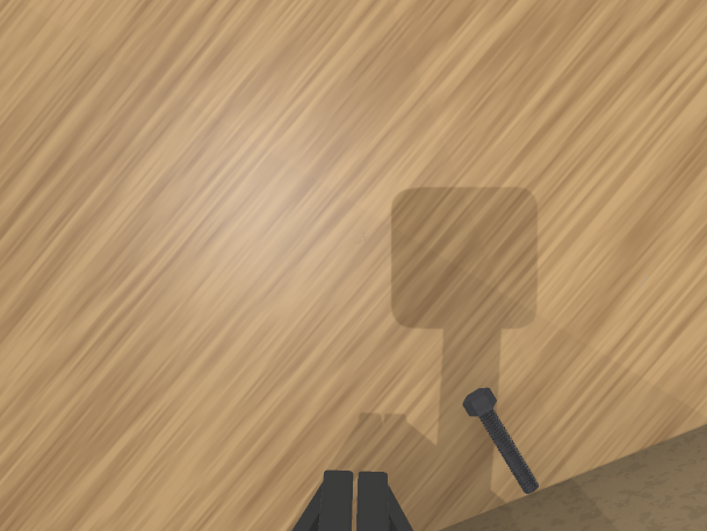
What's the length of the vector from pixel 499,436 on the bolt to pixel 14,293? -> 142 mm
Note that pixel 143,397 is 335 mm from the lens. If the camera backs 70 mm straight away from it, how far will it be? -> 405 mm
